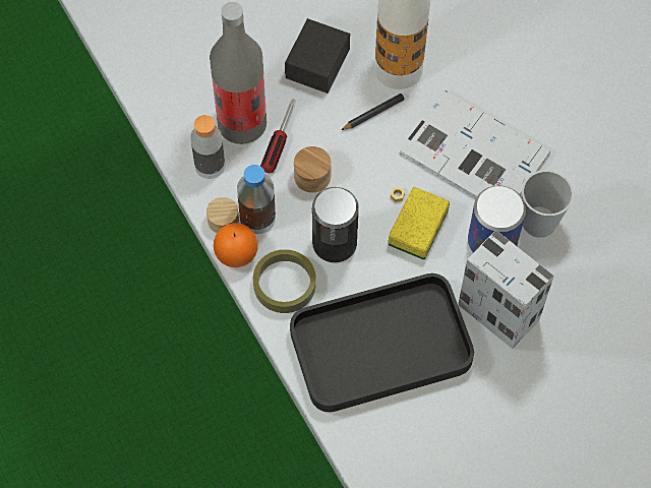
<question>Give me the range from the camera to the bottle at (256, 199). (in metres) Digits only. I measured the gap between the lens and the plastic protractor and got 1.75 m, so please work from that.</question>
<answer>2.2</answer>
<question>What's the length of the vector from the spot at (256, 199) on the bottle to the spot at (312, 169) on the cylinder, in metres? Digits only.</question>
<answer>0.13</answer>
